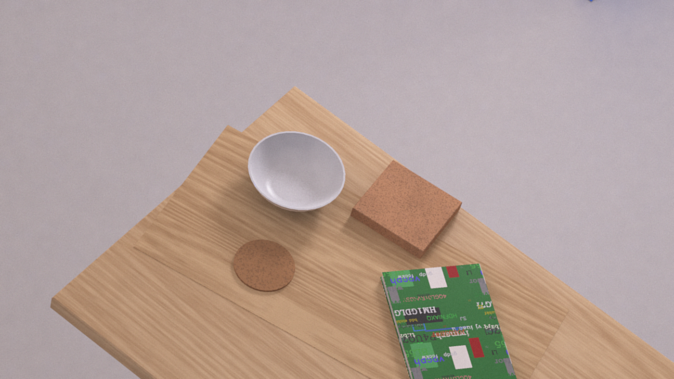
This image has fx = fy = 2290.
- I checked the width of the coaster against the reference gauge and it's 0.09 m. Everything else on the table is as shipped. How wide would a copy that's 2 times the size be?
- 0.18 m
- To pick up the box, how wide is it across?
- 0.13 m
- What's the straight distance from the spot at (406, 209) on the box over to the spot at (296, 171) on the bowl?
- 0.18 m
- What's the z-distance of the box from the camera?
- 3.42 m
